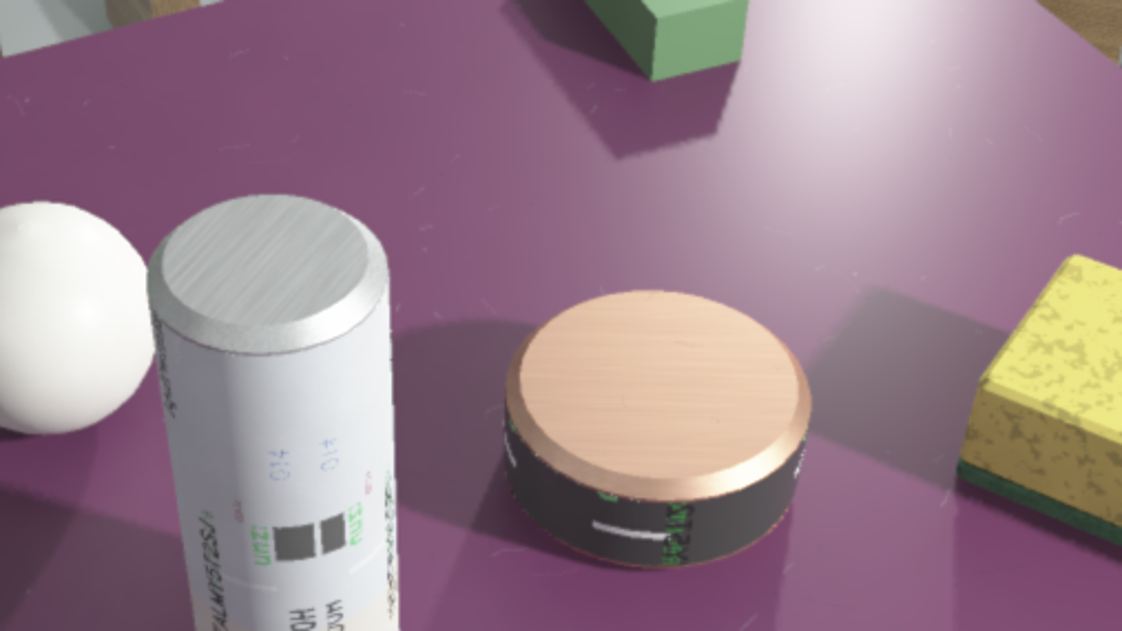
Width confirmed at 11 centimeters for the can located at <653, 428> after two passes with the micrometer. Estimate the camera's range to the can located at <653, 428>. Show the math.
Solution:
Physical size ≈ 11.0 cm (as stated)
Edges: (506, 423), (807, 435)
Size in pixels = sqrt((807 - 506)^2 + (435 - 423)^2) = 301 px
Focal length ≈ 1940 px
Depth = focal length * physical size / size in pixels = 1940 * 11.0 / 301 = 70.9 cm
